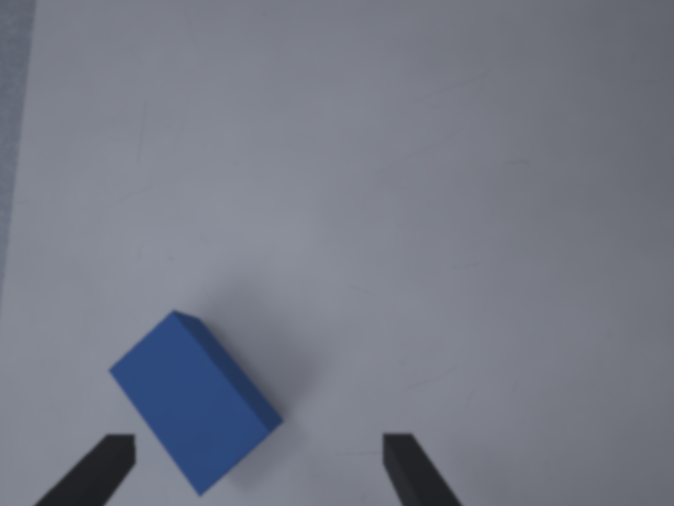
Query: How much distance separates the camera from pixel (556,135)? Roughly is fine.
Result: 26 cm
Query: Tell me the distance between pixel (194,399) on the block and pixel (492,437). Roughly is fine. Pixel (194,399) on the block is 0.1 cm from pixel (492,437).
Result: I think there's been a mix-up: it looks like 15 cm, not 0.1 cm.
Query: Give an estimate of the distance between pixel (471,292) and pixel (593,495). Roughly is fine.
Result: 11 cm
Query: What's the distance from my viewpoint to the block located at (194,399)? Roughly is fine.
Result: 19 cm
